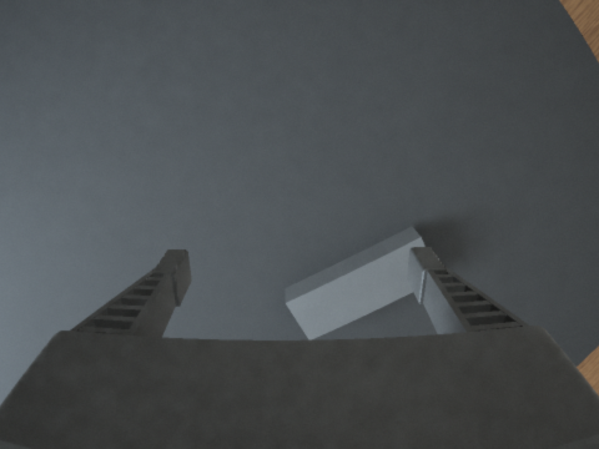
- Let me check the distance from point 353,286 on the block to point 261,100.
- Roughly 14.8 centimeters.
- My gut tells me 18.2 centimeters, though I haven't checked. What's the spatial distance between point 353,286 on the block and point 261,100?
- Roughly 14.8 centimeters.
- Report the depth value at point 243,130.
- Roughly 27.5 centimeters.
